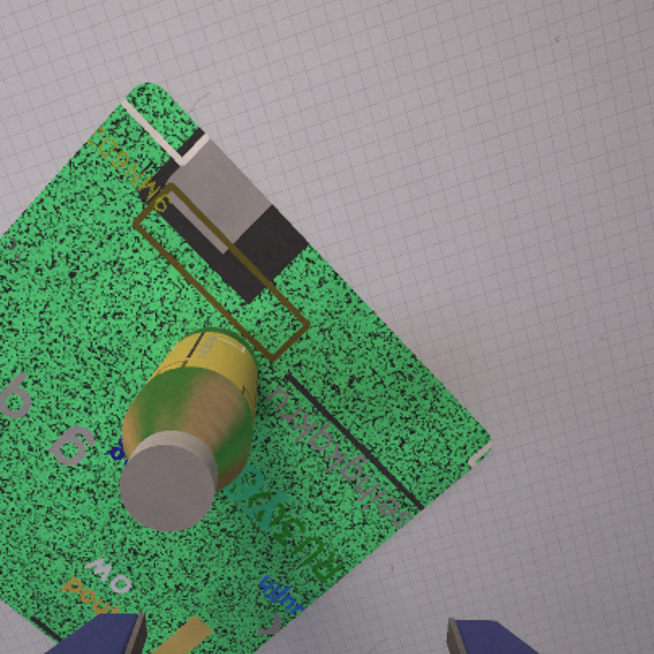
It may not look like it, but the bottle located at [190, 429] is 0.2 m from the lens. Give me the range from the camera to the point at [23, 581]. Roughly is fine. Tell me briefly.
0.34 m from the camera.
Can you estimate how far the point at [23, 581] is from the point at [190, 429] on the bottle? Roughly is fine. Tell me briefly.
Straight line: 0.23 m.
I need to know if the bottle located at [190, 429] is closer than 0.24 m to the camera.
yes
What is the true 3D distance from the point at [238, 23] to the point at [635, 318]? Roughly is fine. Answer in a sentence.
I get 0.25 m.
